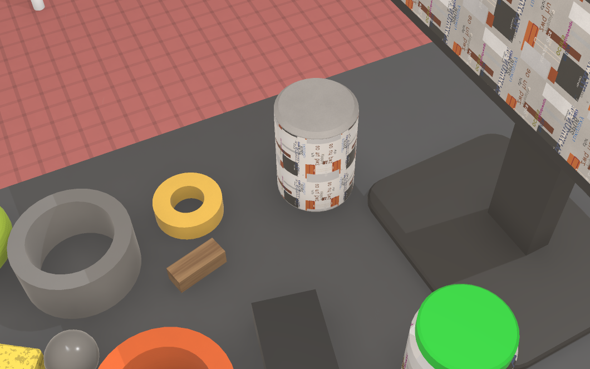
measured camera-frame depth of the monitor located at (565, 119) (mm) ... 528
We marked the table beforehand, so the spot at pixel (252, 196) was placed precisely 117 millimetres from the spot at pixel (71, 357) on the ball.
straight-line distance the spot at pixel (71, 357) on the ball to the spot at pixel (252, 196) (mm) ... 117
